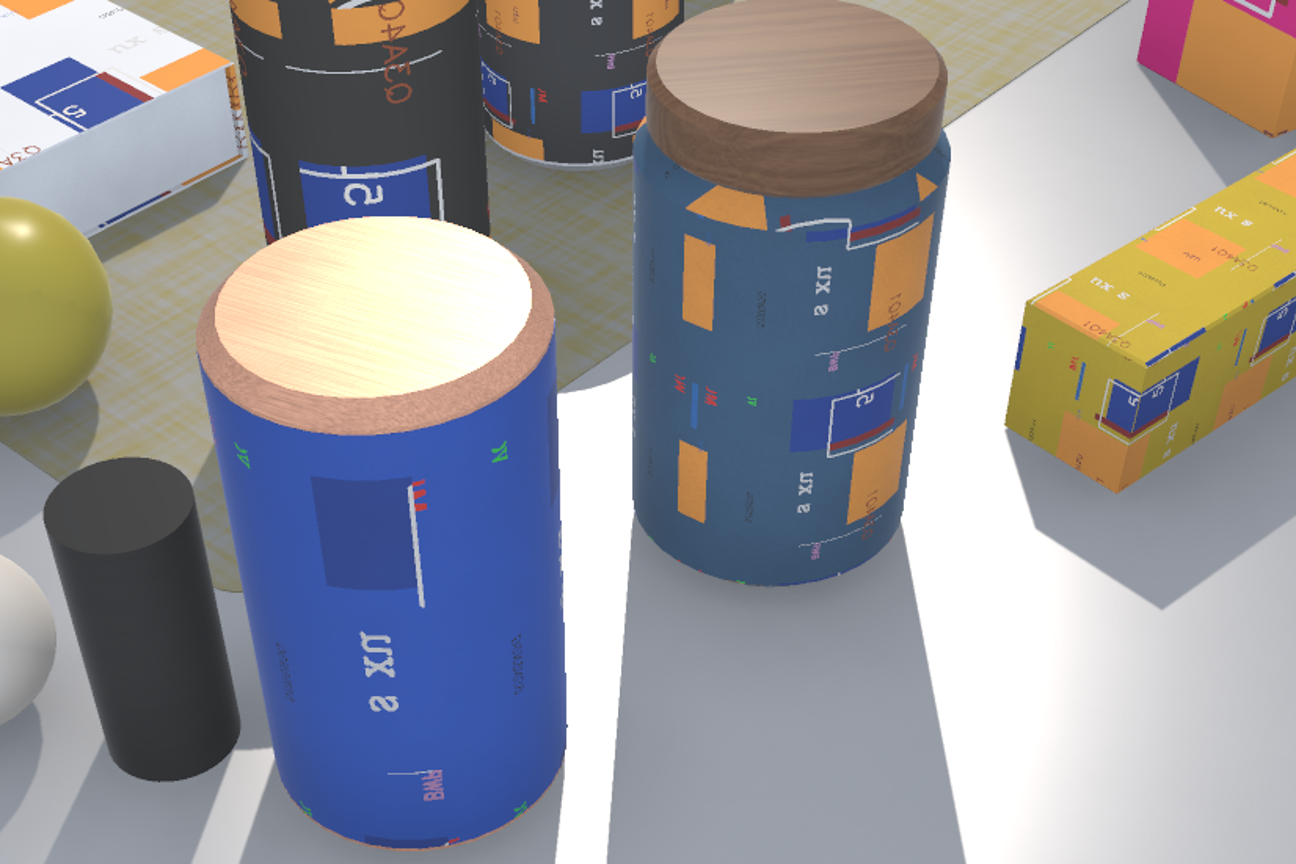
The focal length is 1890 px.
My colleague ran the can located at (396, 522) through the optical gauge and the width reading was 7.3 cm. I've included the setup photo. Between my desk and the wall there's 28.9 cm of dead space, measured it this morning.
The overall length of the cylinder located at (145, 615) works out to 8.6 cm.
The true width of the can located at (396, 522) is 7.3 cm.
